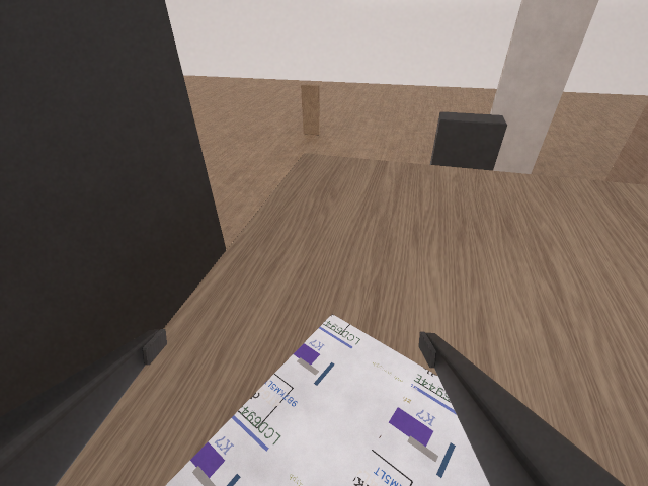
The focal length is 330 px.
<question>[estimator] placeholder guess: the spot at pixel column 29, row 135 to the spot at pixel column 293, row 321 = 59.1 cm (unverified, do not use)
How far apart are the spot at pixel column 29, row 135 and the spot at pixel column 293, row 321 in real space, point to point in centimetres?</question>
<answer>46.8 cm</answer>
